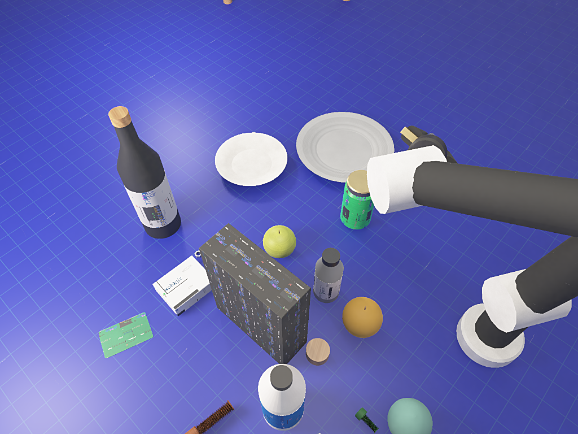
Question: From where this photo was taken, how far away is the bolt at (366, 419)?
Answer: 71.4 cm

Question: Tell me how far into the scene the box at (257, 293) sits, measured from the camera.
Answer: 62.5 cm

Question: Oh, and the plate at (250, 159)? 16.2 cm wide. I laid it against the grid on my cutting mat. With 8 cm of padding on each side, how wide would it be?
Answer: 32.2 cm

